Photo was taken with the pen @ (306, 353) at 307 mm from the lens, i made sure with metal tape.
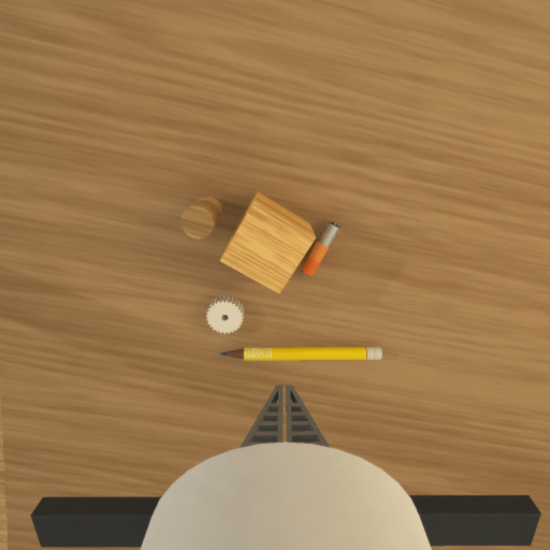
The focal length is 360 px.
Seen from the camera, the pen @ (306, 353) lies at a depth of 307 mm.
